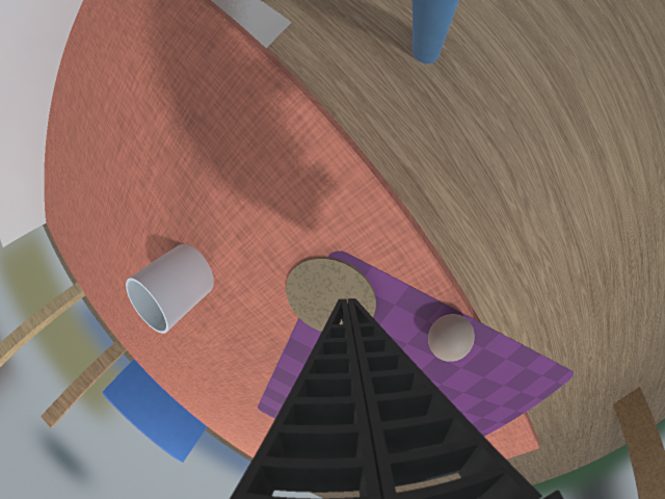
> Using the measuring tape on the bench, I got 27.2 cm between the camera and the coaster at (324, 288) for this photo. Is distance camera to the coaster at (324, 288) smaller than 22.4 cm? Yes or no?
no
